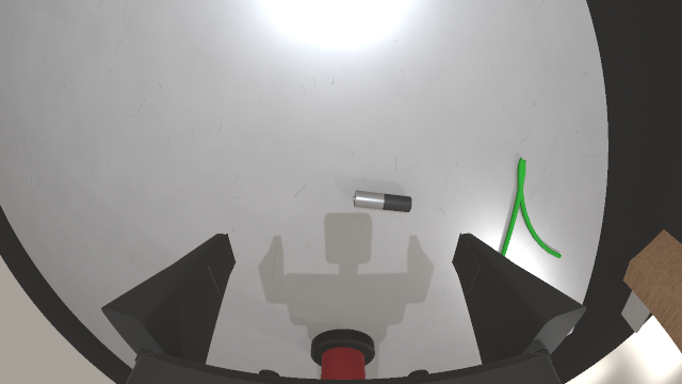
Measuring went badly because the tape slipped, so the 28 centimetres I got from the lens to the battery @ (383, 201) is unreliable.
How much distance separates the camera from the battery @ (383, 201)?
I'd estimate 22.8 centimetres.
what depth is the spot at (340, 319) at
Estimated at 31.4 centimetres.
